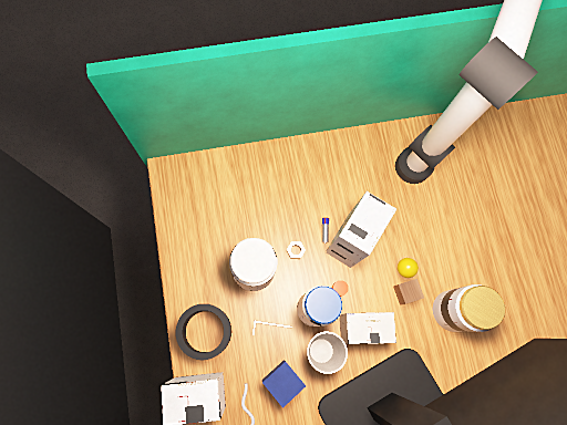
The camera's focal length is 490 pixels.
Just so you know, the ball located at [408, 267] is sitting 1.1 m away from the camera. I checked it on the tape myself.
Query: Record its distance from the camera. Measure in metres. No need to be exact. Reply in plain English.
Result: The ball located at [408, 267] is at a depth of 1.1 m.
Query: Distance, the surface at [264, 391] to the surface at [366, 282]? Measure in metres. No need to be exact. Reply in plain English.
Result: Between the surface at [264, 391] and the surface at [366, 282], the distance is 0.33 m.
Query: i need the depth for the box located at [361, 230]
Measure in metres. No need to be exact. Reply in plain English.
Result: Along the camera's viewing axis, the box located at [361, 230] is 0.96 m out.
